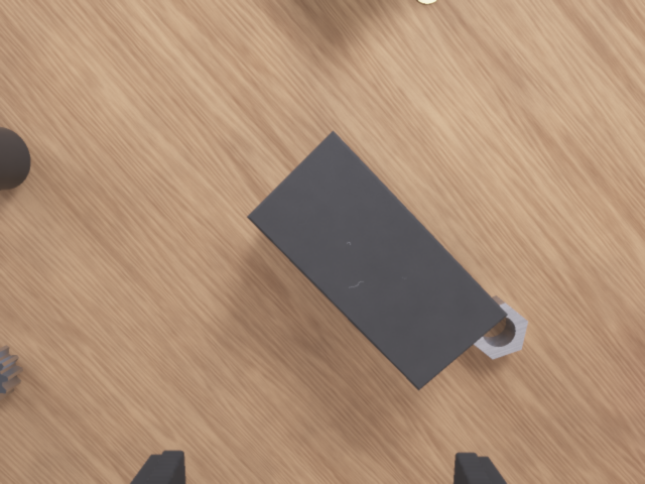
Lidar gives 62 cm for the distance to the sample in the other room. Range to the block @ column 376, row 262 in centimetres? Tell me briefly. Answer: Looks like 21.3 cm.
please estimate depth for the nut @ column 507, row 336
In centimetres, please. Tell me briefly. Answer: It's roughly 28.6 cm from the lens.
